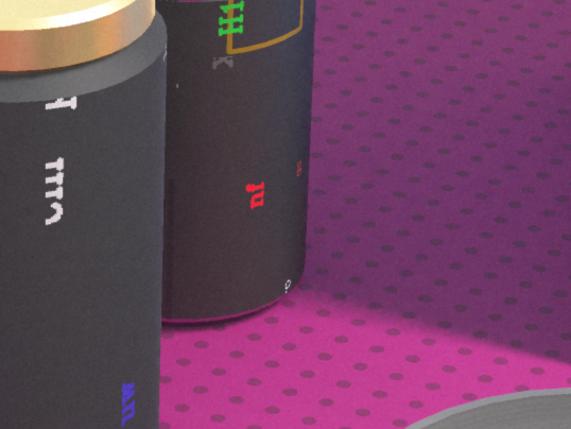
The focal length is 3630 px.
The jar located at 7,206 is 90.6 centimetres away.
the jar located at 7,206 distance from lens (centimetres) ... 90.6
